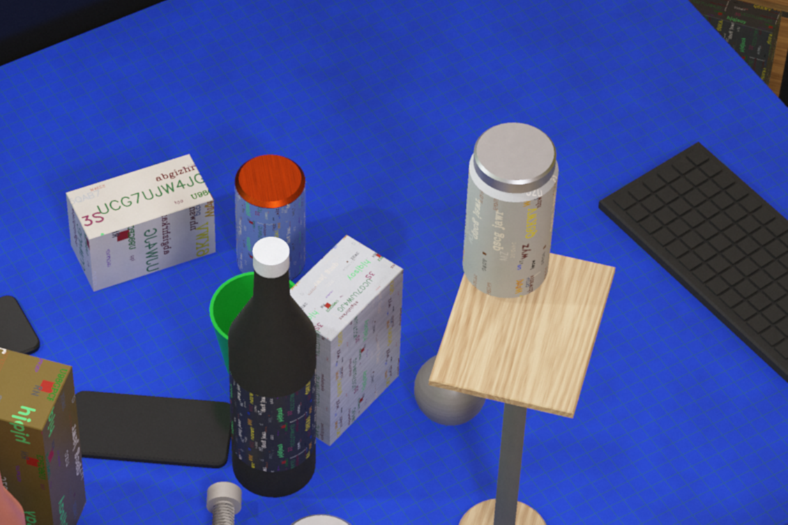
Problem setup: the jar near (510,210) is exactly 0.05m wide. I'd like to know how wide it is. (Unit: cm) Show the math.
Physical size = 5.0 cm (from the question)
Answer: 5.0 cm
